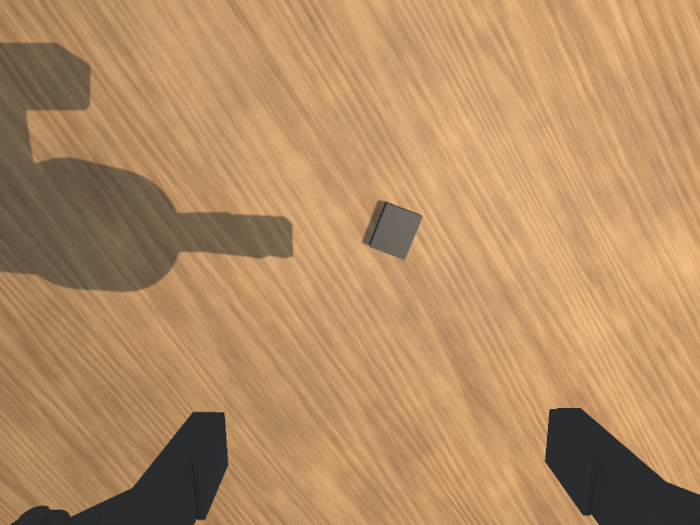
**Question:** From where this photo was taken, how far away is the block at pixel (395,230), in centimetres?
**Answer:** 32 cm

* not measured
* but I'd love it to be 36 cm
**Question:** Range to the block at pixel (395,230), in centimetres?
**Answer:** 32 cm

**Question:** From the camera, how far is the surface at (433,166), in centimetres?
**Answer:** 32 cm

